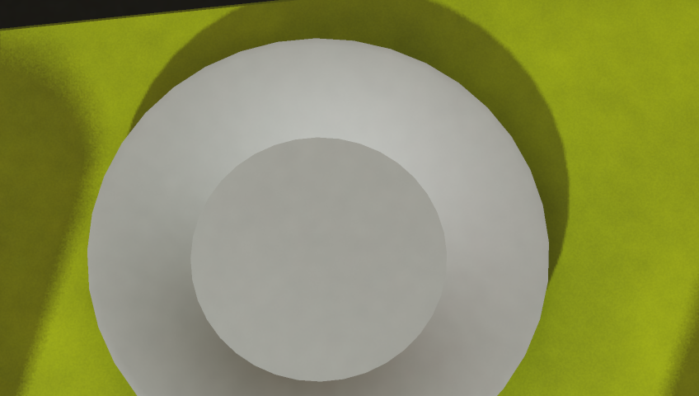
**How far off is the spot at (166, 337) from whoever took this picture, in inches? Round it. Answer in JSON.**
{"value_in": 22}

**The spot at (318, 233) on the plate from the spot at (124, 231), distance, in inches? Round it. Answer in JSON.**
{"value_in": 3}

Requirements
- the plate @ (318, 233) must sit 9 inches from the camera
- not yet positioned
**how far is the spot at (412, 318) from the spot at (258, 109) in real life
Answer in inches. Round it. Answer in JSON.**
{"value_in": 4}

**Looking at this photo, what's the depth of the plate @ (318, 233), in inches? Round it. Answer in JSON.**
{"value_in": 23}

